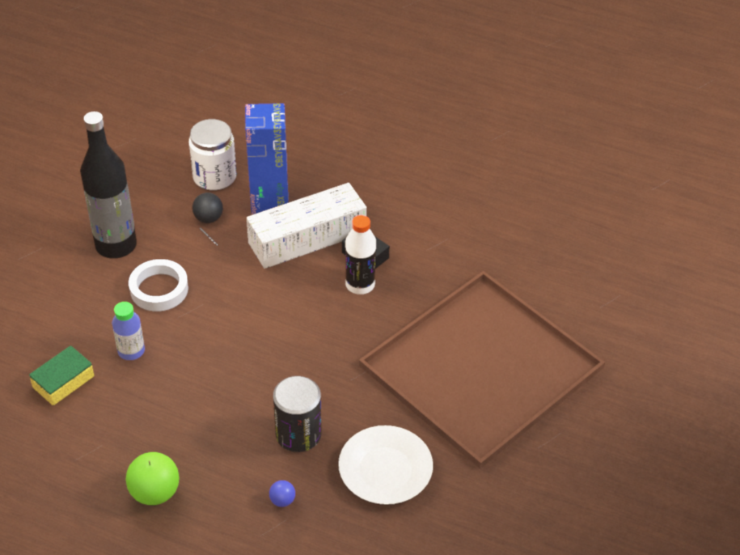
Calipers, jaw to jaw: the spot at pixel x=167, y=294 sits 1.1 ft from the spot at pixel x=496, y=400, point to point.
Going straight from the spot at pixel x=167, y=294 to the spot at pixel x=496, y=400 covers 1.1 ft.
